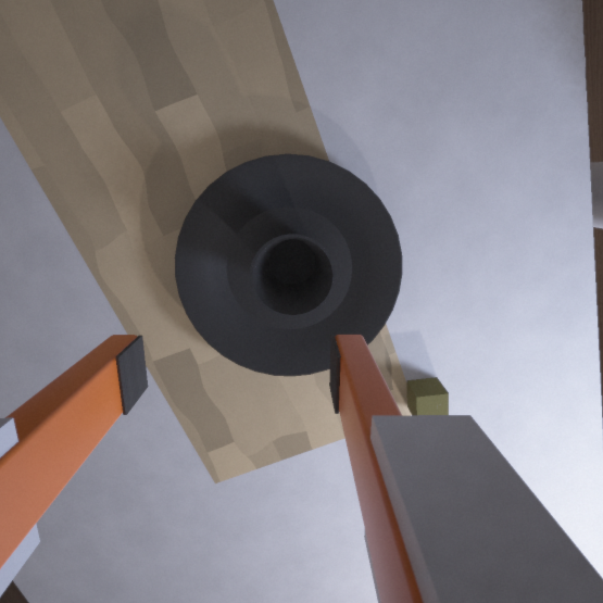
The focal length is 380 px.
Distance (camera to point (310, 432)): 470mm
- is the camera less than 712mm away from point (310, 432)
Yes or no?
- yes
